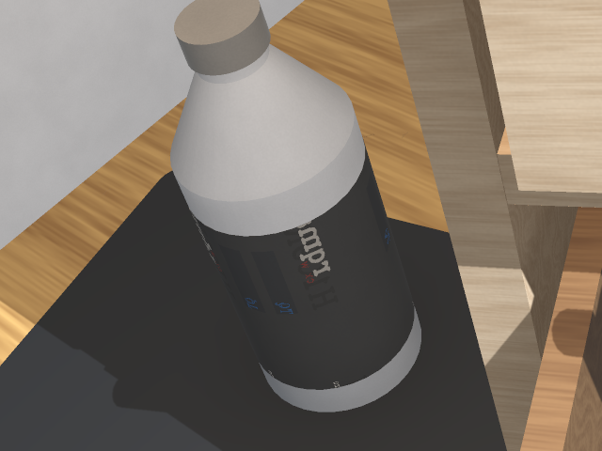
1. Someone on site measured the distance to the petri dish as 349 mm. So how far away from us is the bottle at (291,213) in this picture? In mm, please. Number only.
454
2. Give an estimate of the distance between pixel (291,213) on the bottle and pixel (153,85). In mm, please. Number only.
371
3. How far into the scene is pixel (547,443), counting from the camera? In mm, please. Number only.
251
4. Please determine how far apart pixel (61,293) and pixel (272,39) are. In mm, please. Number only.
196
